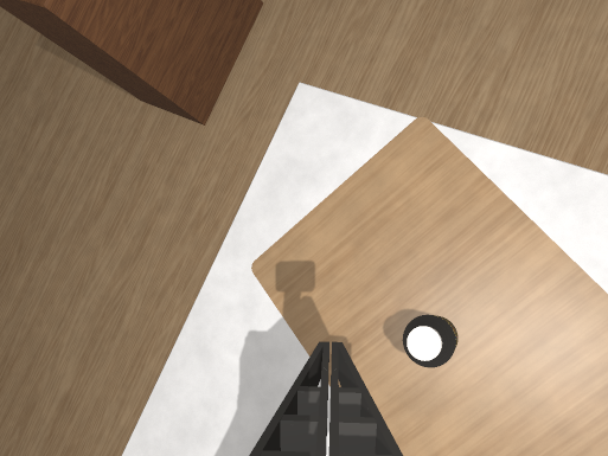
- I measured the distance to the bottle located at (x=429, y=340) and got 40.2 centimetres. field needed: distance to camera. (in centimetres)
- 40.2 centimetres
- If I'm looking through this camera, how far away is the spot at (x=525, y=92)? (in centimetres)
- about 128 centimetres
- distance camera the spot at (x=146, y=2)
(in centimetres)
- about 131.9 centimetres
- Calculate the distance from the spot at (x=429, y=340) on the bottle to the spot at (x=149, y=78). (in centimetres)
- about 134.7 centimetres
